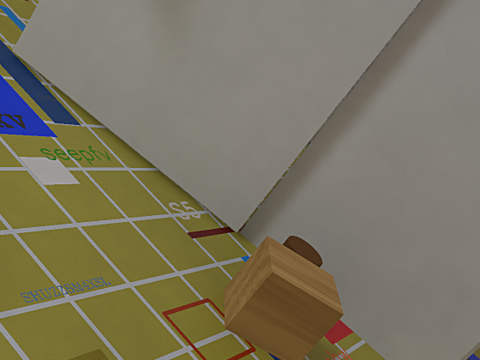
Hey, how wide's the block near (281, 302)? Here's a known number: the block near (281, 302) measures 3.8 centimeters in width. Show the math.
Real span = 3.8 cm (your figure)
Answer: 3.8 cm
